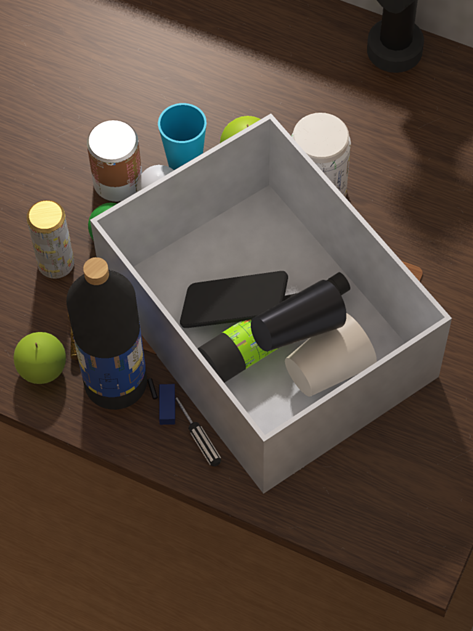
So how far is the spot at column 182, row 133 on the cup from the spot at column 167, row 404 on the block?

Approx. 1.4 ft

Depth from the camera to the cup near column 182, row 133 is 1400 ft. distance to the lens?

It looks closer to 7.7 ft, so I'd double-check that 1400 ft.

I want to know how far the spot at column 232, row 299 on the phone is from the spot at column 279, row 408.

Approx. 0.5 ft

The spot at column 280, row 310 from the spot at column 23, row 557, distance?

Approx. 3.5 ft

